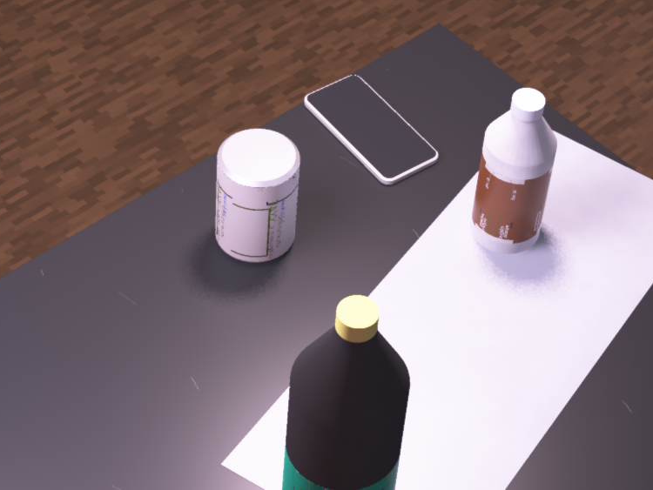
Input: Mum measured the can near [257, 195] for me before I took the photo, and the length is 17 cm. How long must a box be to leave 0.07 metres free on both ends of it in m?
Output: 0.31 metres
